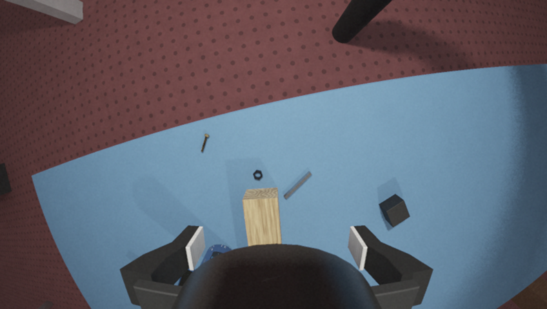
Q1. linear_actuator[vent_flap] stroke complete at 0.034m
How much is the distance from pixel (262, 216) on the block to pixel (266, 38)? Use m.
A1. Measured point to point, pixel (262, 216) on the block and pixel (266, 38) are 0.815m apart.

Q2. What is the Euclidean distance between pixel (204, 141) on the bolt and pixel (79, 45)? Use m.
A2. From pixel (204, 141) on the bolt to pixel (79, 45) it is 1.212m.

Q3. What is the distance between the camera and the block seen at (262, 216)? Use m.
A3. The block seen at (262, 216) is at a depth of 0.336m.

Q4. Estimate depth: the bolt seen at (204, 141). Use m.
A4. The bolt seen at (204, 141) is at a depth of 0.364m.

